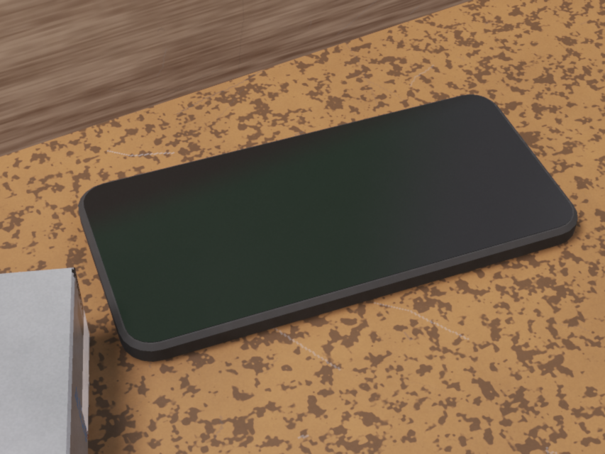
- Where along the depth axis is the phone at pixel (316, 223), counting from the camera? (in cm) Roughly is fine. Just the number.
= 36
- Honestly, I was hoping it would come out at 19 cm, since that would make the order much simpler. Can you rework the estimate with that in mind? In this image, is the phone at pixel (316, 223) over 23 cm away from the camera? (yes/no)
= yes
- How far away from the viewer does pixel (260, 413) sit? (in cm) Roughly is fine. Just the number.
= 32
